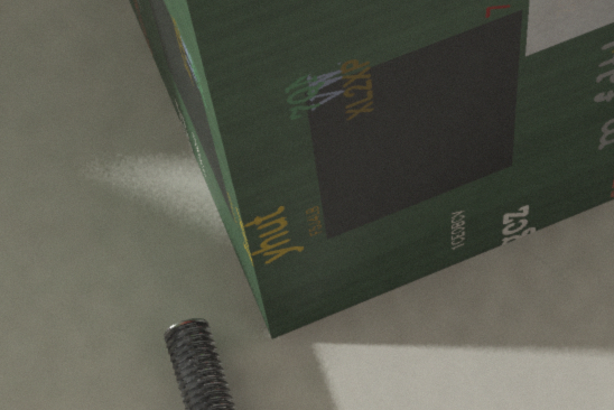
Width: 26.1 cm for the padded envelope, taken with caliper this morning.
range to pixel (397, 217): 20.2 cm
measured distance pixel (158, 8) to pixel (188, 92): 1 cm
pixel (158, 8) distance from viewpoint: 18.7 cm
